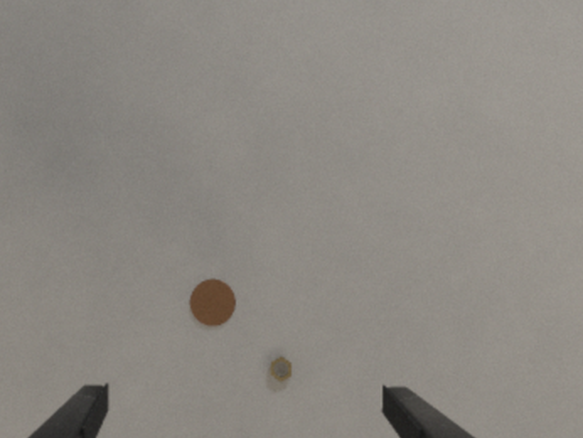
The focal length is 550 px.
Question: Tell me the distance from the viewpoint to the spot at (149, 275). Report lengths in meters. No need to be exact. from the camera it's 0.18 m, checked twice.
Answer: 0.18

